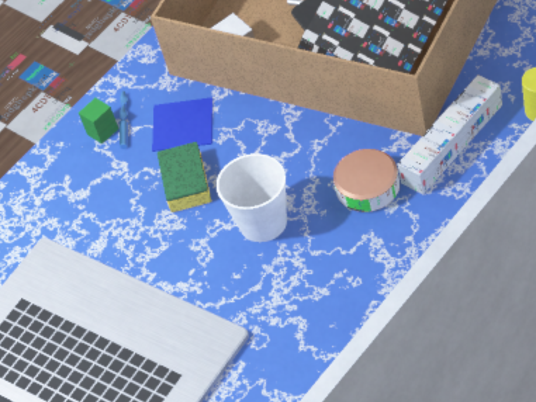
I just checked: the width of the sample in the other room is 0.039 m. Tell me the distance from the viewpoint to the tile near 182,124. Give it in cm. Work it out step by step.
Real size ≈ 8.2 cm
Endpoints: (154, 128), (211, 120)
Size in the image = √((211 − 154)² + (128 − 120)²) = 58 px
Focal length ≈ 1760 px
Depth = focal length × real size / size in the image = 1760 × 8.2 / 58 = 248.8 cm
